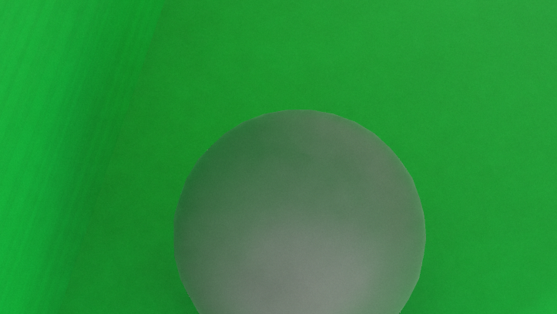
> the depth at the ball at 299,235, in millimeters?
It's roughly 318 millimeters from the lens.
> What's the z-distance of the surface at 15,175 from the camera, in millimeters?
304 millimeters.
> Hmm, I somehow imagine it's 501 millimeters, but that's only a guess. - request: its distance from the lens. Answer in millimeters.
About 304 millimeters from the camera.
